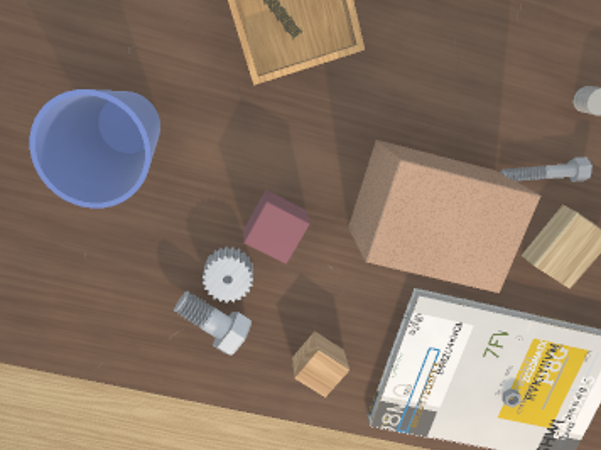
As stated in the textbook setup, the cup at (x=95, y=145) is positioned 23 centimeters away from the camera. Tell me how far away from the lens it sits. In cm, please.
23 centimeters
